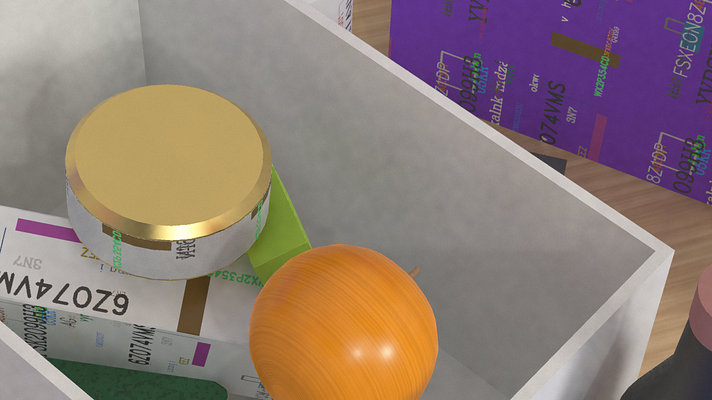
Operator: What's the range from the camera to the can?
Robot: 28 inches.
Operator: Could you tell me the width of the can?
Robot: 3.3 inches.
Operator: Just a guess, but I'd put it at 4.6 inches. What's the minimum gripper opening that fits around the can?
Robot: 3.3 inches.
